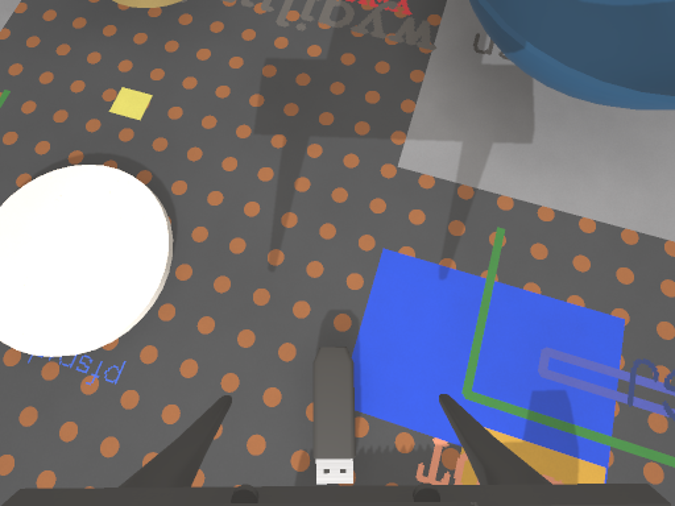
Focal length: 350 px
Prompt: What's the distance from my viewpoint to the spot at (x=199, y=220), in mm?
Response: 164 mm

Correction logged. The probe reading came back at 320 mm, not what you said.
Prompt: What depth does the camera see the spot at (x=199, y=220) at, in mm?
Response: 320 mm

